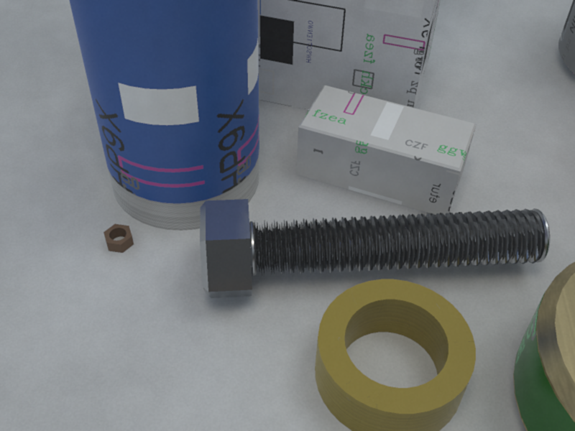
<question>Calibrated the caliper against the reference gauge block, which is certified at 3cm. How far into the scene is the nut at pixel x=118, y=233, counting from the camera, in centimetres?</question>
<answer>~26cm</answer>
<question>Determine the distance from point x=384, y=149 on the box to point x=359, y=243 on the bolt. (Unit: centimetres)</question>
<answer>~5cm</answer>
